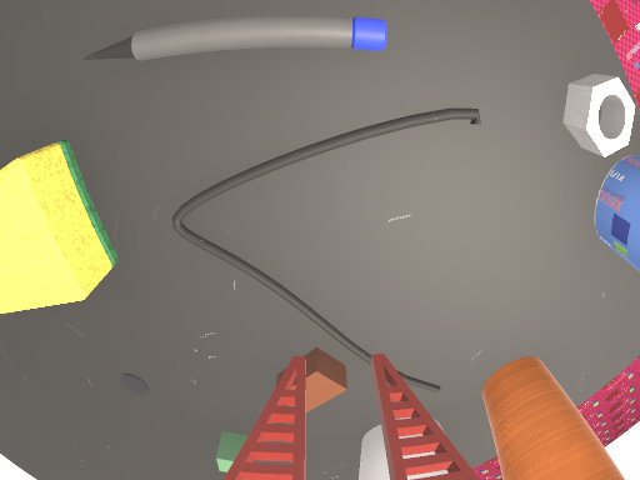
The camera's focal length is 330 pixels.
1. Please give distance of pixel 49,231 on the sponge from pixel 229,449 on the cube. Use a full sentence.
The Euclidean distance from pixel 49,231 on the sponge to pixel 229,449 on the cube measures 19.2 cm.
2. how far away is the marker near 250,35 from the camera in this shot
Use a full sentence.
Along the camera's viewing axis, the marker near 250,35 is 9.5 cm out.
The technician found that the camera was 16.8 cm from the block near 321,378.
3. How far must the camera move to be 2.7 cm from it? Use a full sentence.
It works out to 14.1 cm.
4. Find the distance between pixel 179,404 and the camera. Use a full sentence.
Seen from the camera, pixel 179,404 lies at a depth of 21.5 cm.
